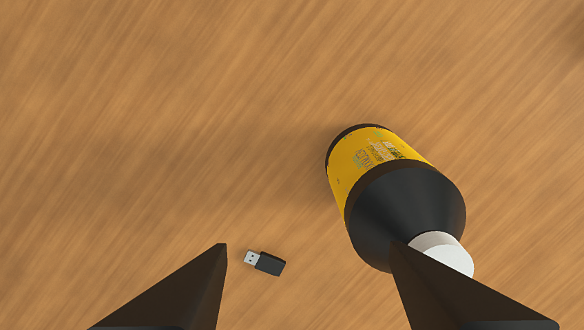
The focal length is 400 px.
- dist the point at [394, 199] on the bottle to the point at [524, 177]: 20.9cm.
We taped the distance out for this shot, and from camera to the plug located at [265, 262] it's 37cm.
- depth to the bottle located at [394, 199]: 21.8cm.
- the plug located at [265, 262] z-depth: 37cm.
